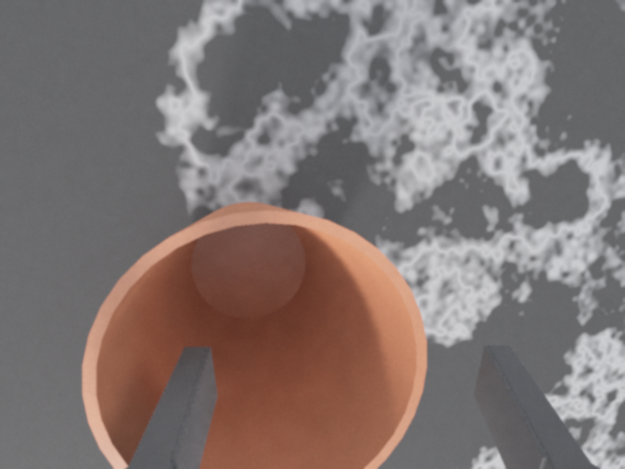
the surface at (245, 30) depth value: 19.3 cm
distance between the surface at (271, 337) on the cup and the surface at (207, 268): 4.6 cm
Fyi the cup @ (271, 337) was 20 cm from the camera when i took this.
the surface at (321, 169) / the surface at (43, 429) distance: 19 cm
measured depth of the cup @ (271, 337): 20 cm
